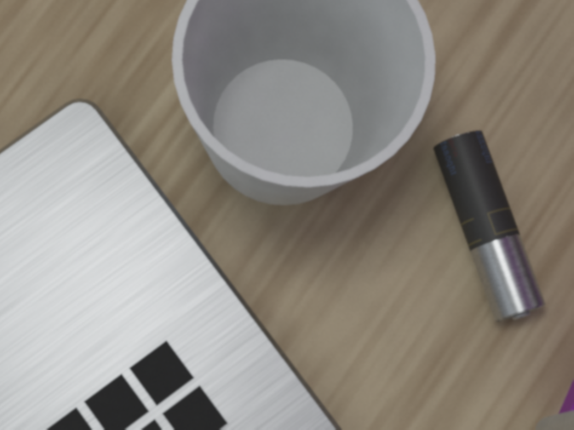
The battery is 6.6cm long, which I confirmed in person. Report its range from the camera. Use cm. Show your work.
Physical size = 6.6 cm, as given
Edges: (456, 135), (522, 317)
Size in pixels = sqrt((522 - 456)^2 + (317 - 135)^2) = 194 px
Focal length: about 1540 px
Depth = focal length * physical size / size in pixels = 1540 * 6.6 / 194 = 52.4 cm
